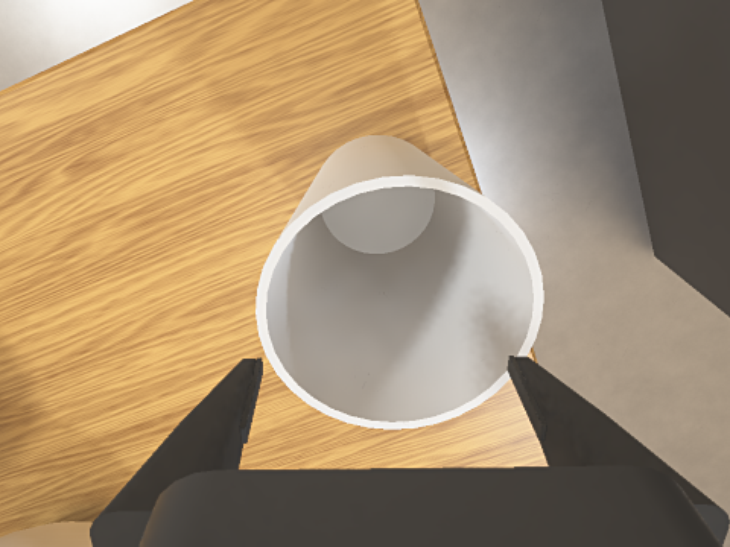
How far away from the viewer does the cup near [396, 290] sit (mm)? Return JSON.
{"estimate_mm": 259}
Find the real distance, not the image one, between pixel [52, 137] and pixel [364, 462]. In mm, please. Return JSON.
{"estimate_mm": 240}
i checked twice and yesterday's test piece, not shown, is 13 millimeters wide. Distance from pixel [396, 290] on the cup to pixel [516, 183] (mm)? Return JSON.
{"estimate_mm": 759}
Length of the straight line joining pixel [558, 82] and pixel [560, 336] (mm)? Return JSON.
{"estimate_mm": 458}
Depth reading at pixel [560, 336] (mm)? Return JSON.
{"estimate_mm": 1094}
